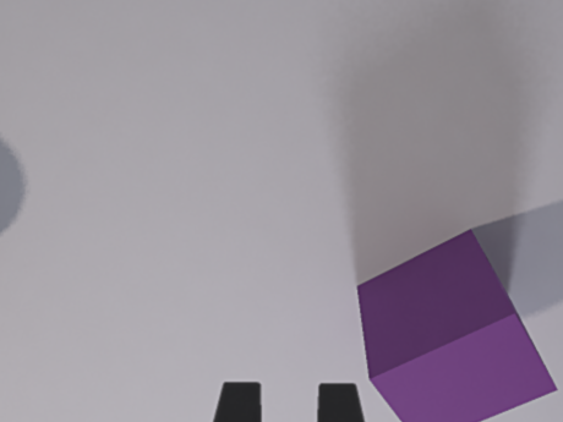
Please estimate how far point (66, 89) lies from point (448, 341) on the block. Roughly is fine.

Close to 17 centimetres.

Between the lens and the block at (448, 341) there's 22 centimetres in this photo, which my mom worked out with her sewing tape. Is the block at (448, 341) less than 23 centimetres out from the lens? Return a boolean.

true

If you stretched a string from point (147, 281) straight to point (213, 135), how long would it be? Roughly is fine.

Straight line: 9 centimetres.

